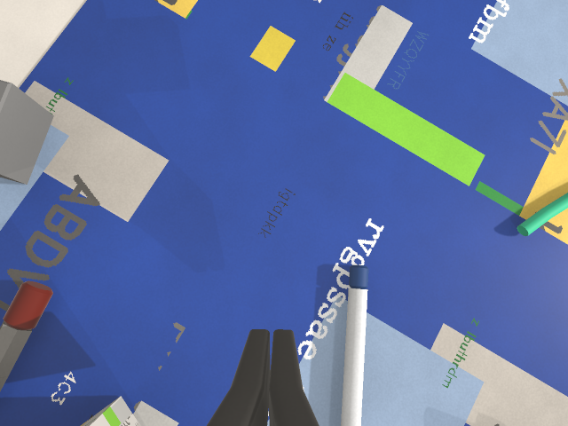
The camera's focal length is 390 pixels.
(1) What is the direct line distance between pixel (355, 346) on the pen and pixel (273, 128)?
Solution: 9 cm.
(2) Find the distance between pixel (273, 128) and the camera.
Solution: 16.1 cm.
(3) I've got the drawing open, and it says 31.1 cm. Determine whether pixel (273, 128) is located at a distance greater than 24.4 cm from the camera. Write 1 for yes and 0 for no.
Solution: 1
